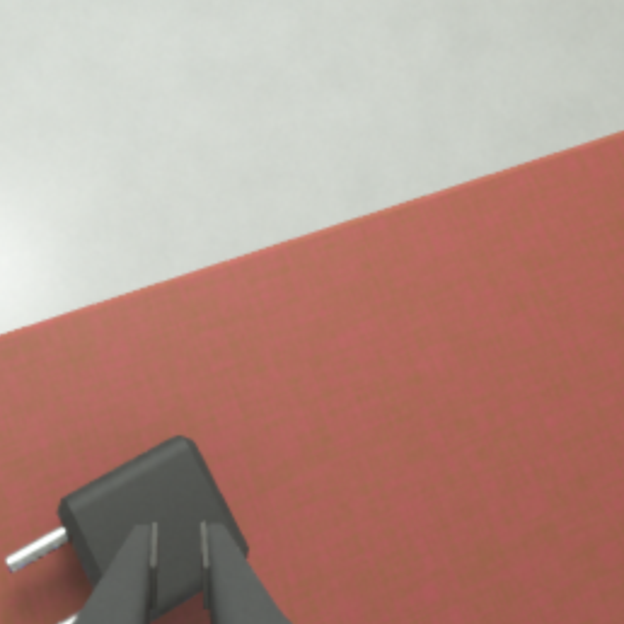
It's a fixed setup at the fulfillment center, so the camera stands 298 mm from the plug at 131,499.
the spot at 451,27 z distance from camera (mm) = 1767
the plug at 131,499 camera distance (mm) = 298
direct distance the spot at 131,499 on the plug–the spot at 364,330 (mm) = 115
